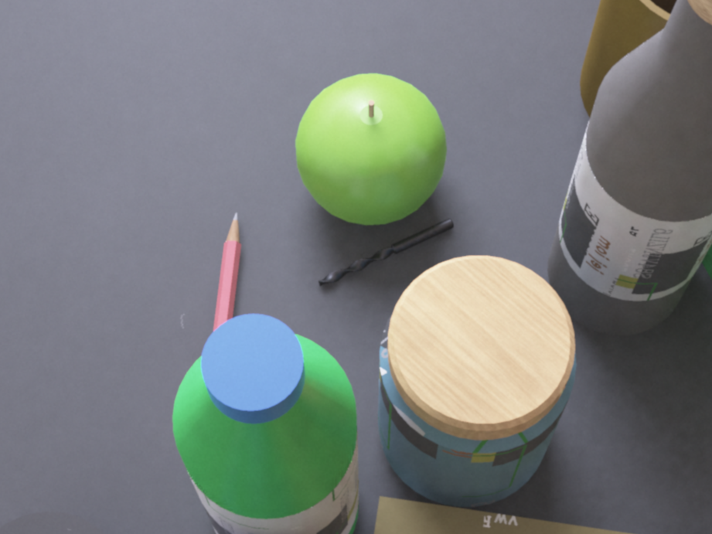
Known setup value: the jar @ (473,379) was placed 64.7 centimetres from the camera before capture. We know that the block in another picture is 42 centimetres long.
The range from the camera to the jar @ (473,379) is 64.7 centimetres.
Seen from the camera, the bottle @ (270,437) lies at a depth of 57.3 centimetres.
